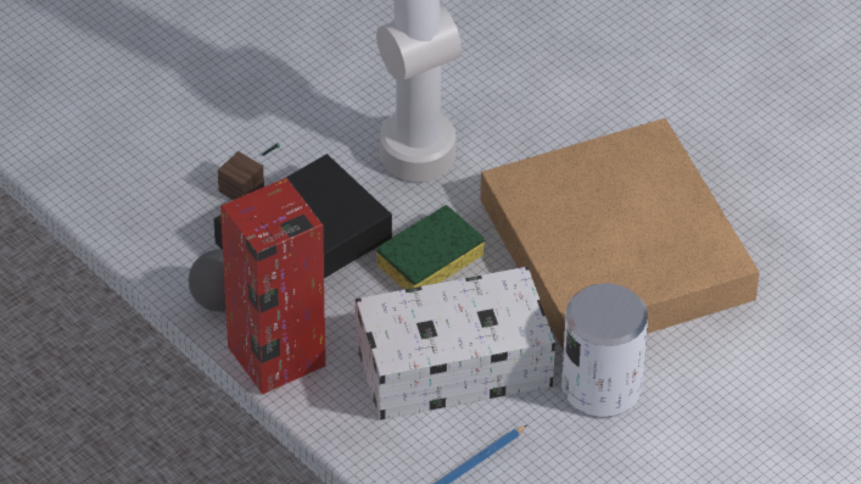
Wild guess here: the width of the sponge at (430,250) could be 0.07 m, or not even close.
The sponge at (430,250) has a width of 0.06 m.
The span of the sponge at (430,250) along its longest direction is 0.09 m.
